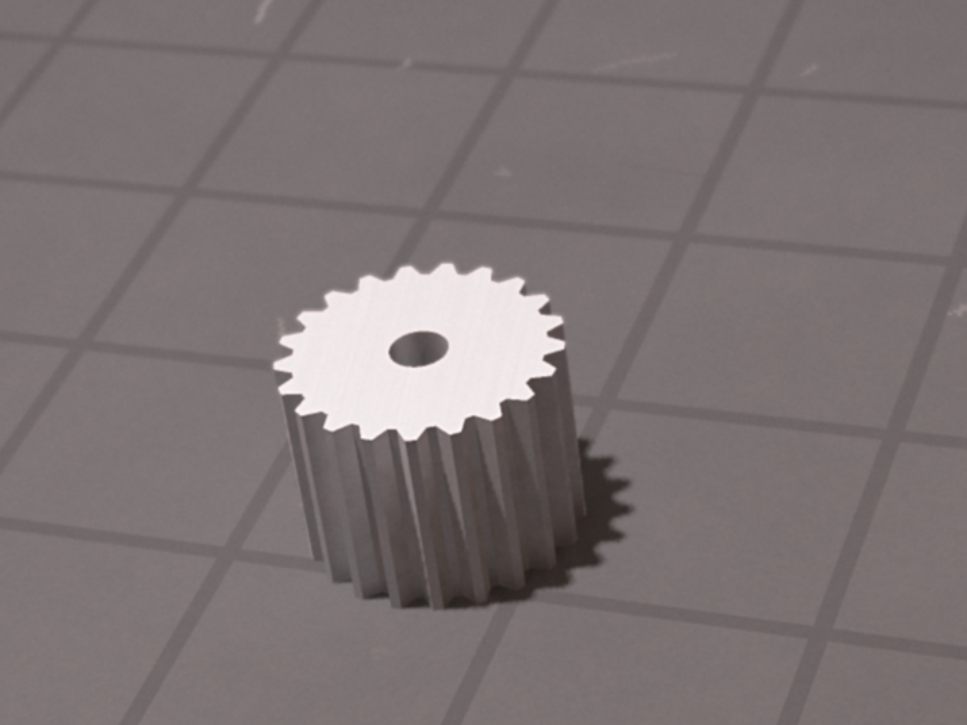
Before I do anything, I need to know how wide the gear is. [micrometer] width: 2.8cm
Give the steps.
Real size ≈ 2.8 cm (your figure)
There's nothing to calculate: the width is 2.8 cm.
